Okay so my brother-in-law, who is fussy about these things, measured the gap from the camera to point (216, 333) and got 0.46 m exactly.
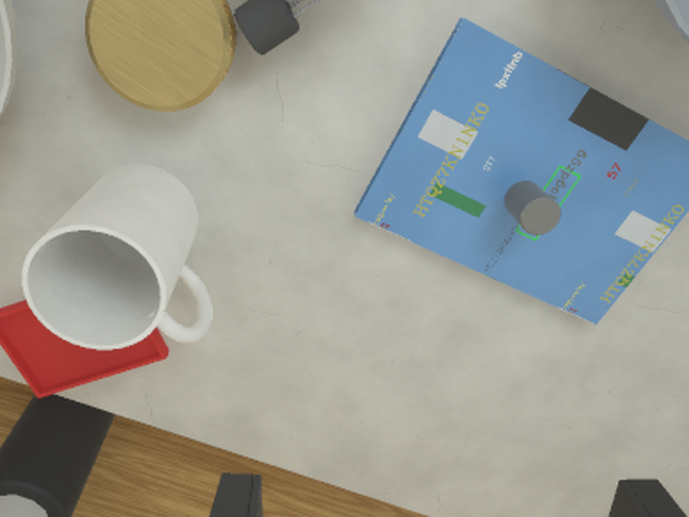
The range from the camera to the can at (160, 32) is 0.33 m.
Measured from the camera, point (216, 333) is 0.46 m away.
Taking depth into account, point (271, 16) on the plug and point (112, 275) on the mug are 0.2 m apart.
